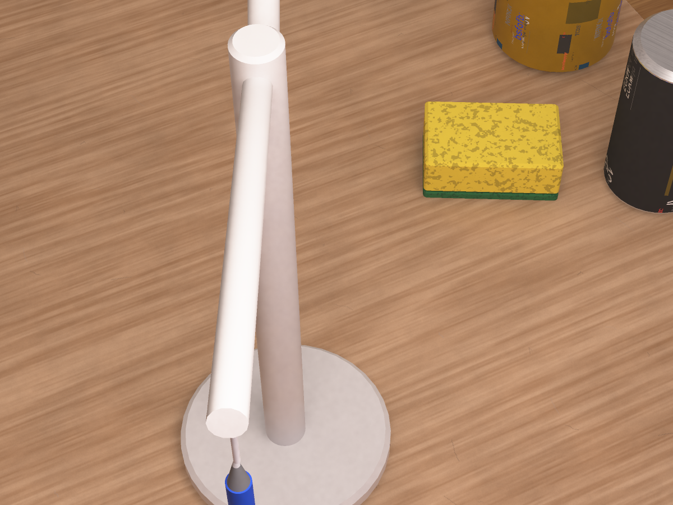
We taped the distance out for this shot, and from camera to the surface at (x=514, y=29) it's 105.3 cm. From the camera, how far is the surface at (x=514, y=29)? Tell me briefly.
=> The depth of the surface at (x=514, y=29) is 105.3 cm.
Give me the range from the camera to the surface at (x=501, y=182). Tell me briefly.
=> The range from the camera to the surface at (x=501, y=182) is 97.7 cm.
